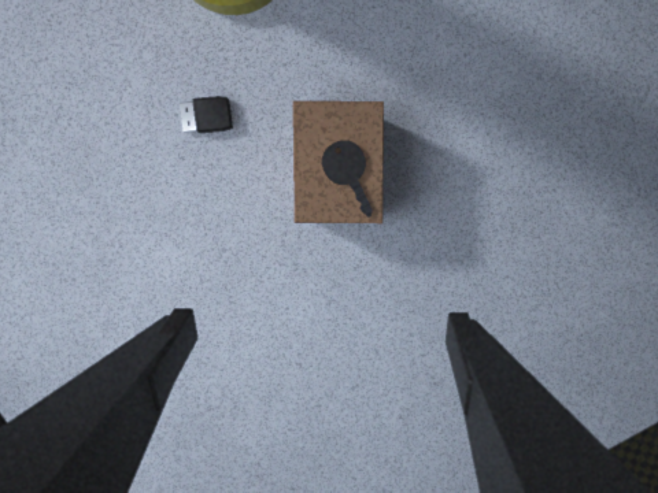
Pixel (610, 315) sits 0.345 meters from the camera.
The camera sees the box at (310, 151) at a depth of 0.282 meters.
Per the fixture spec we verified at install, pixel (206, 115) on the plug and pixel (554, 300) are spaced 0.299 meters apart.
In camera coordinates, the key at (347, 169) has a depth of 0.279 meters.
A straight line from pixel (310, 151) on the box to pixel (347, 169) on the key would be 0.026 meters long.
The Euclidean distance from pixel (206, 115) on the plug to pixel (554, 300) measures 0.299 meters.
